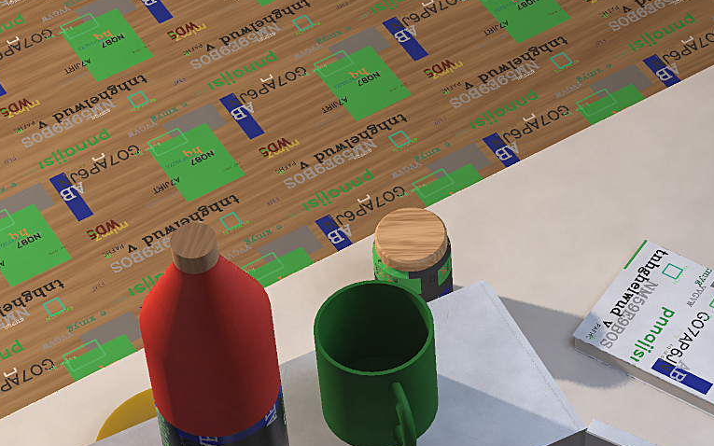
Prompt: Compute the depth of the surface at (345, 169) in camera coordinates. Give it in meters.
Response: ~3.48 m

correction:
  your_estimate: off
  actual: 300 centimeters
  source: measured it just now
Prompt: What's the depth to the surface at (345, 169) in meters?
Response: 3 m

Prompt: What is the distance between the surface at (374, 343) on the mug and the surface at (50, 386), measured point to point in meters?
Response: ~1.11 m

